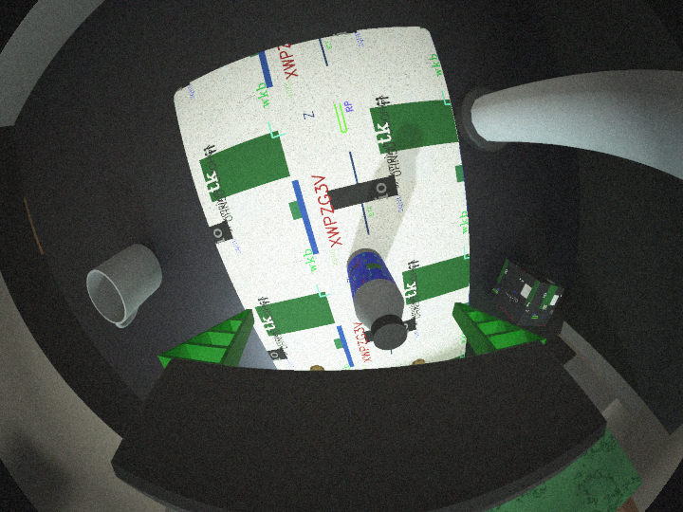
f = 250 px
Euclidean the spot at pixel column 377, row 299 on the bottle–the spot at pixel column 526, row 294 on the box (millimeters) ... 250
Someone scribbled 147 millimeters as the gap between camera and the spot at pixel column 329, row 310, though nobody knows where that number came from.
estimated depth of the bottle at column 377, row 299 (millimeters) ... 220
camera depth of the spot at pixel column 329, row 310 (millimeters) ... 358
